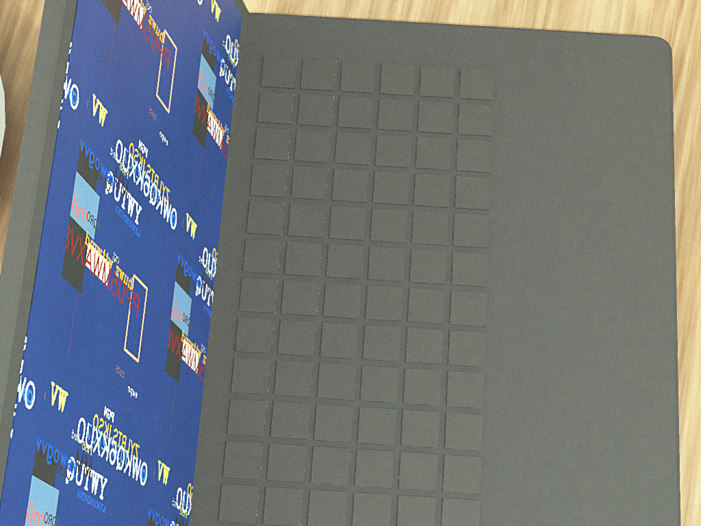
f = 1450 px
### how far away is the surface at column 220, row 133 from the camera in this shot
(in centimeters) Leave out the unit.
66.1

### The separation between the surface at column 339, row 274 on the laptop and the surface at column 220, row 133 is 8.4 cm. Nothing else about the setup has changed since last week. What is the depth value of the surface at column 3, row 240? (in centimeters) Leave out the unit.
68

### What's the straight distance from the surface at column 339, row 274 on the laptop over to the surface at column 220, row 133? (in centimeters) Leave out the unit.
8.4

